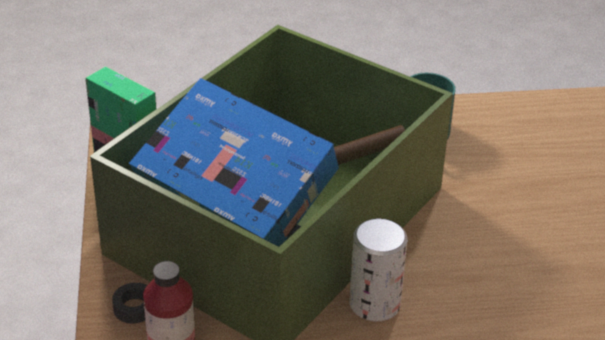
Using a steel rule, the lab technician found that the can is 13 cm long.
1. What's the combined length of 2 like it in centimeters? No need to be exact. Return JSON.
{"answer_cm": 26}
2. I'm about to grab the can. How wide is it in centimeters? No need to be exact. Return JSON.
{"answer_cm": 6}
